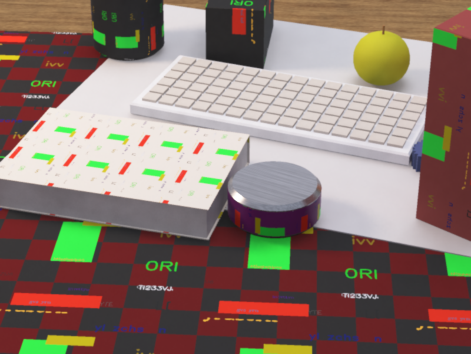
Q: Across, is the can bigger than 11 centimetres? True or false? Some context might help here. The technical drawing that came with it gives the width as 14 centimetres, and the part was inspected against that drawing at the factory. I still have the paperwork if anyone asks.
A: true
